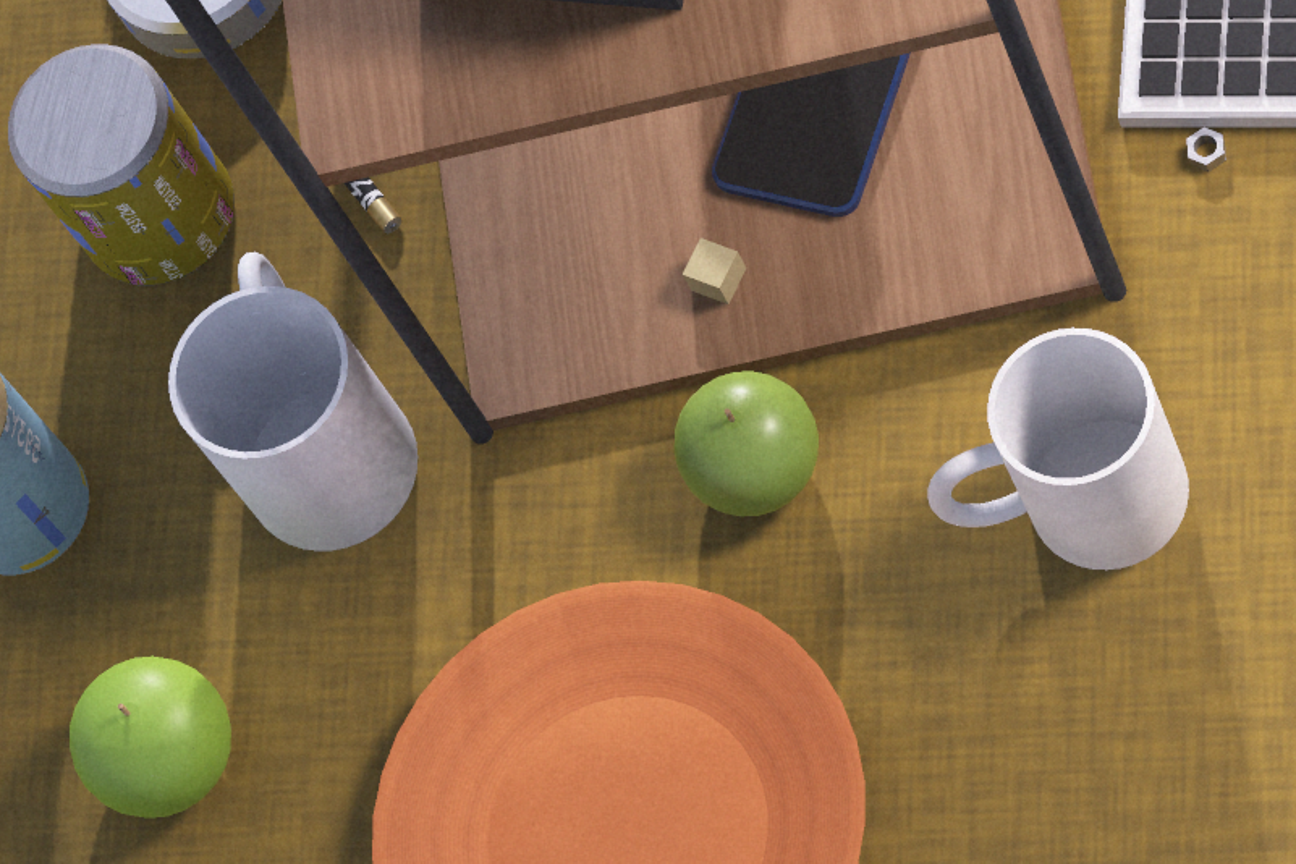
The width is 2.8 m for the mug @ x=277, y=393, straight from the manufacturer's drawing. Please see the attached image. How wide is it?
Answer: That 2.8 m doesn't fit this picture. I'd estimate 0.08 m.
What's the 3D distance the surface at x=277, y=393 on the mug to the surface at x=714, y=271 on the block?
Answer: approximately 0.21 m
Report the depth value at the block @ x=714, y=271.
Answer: approximately 2.54 m
